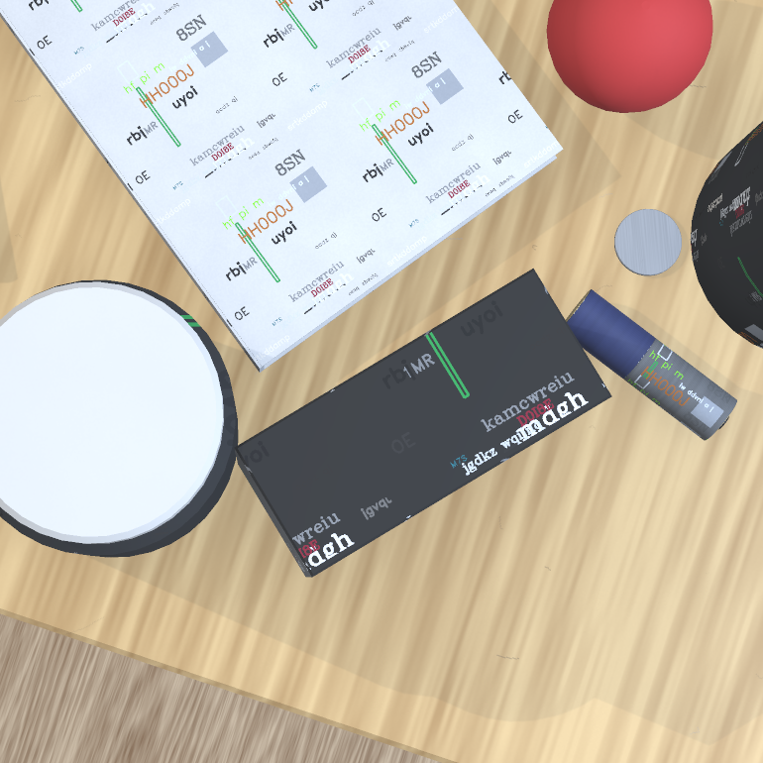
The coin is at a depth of 26.5 in.
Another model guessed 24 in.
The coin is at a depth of 26.5 in.
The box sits 22.8 in from the camera.
